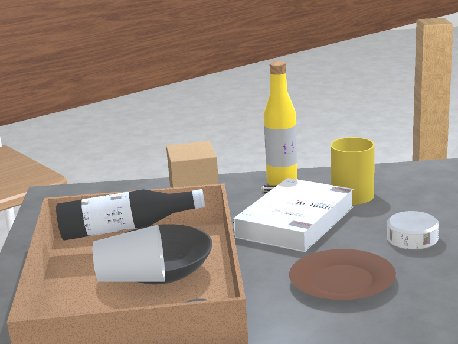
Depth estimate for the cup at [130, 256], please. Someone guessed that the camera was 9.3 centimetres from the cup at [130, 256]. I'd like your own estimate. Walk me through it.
Actual span ≈ 9.6 cm
Edge pixels: (93, 261), (162, 253)
Span in the image = sqrt((162 - 93)^2 + (261 - 253)^2) = 69 px
Focal length ≈ 870 px
Distance = focal length * actual span / span in the image = 870 * 9.6 / 69 = 121.0 cm
